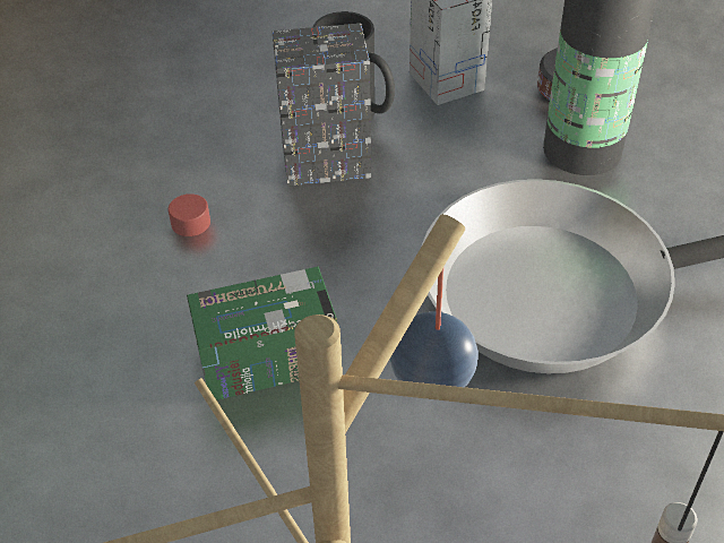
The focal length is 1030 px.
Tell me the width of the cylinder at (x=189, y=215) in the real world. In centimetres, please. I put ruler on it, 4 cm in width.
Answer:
4 cm
